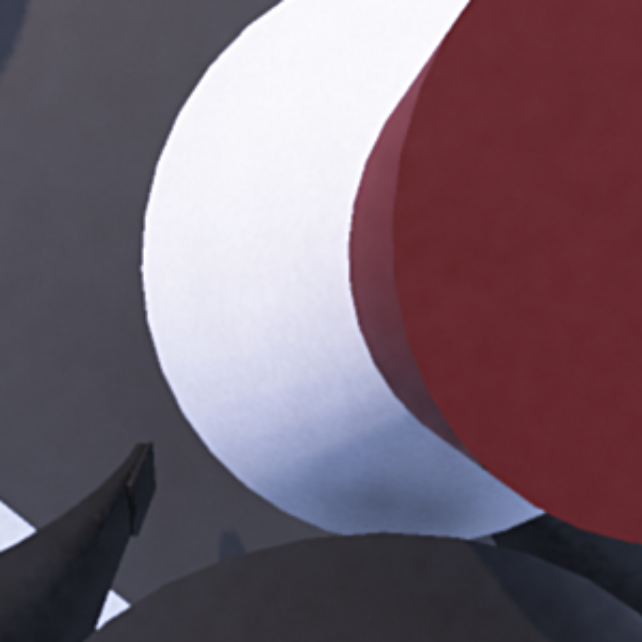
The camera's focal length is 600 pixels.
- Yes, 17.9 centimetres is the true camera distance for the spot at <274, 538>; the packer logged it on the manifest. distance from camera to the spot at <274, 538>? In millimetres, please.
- 179 millimetres
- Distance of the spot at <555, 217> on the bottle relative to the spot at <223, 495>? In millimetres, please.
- 166 millimetres
